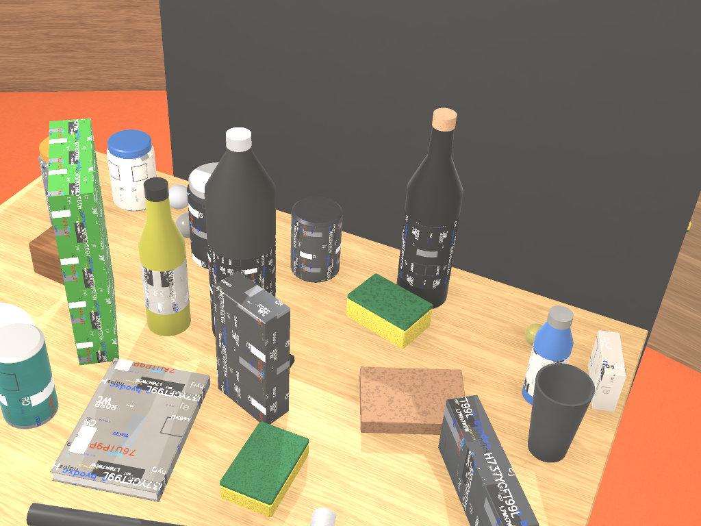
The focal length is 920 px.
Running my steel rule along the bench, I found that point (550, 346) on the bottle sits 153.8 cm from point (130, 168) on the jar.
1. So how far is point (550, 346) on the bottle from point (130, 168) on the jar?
153.8 cm
